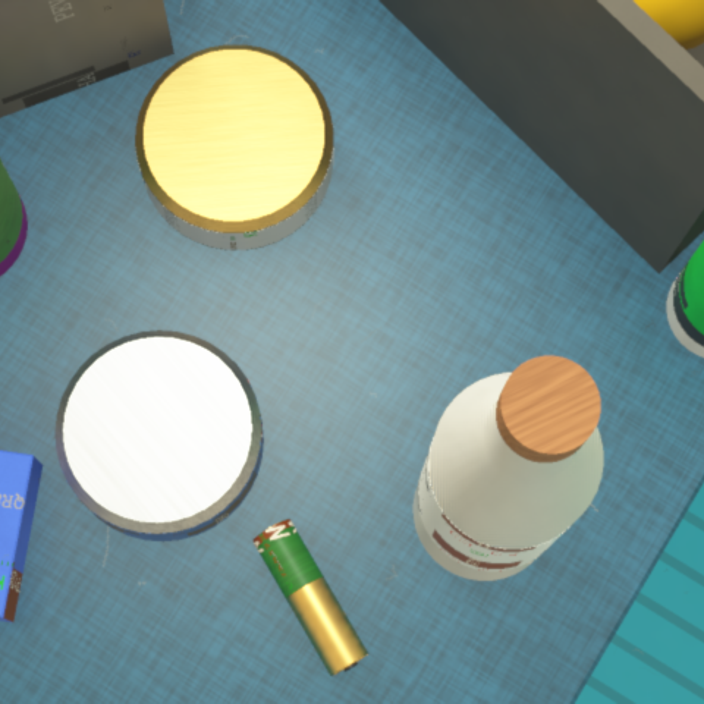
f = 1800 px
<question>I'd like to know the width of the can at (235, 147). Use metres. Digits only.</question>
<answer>0.084</answer>
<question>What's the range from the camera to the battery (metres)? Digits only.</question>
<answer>0.739</answer>
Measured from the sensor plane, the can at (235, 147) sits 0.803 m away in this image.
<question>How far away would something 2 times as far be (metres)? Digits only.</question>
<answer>1.606</answer>
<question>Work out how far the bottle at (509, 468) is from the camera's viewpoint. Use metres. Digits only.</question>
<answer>0.606</answer>
